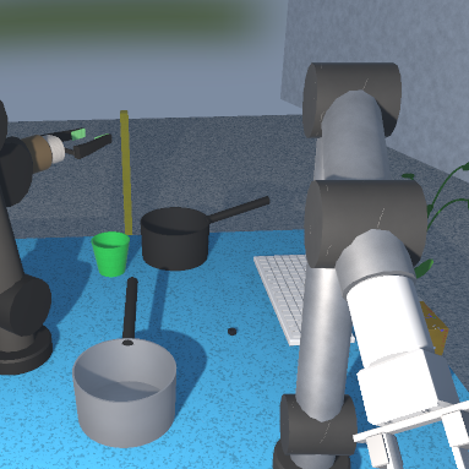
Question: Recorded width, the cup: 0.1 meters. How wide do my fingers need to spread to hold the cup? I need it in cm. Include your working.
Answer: True size ≈ 10.0 cm, as given
There's nothing to calculate: the width is 10.0 cm.
